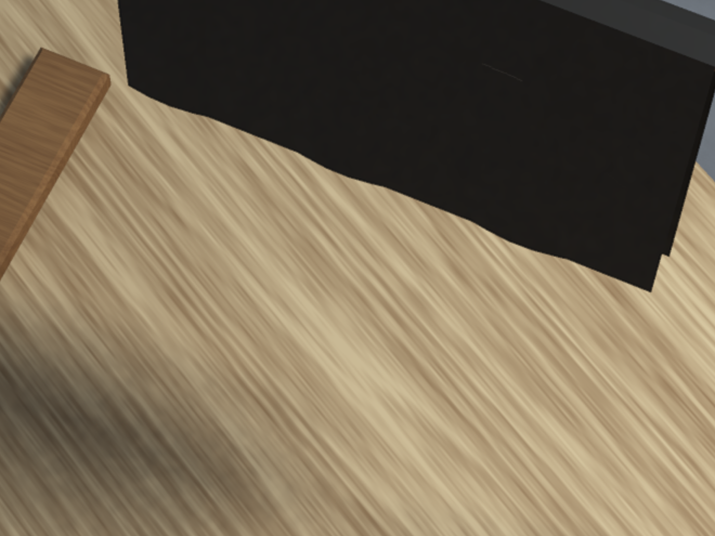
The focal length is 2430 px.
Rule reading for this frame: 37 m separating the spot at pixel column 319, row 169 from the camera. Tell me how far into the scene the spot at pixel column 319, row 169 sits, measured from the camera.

I think there's been a mix-up: it looks like 37 inches, not 37 m.

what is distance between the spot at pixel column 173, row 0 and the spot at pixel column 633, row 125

about 5.4 inches

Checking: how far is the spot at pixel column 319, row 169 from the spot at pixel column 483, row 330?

about 3.6 inches

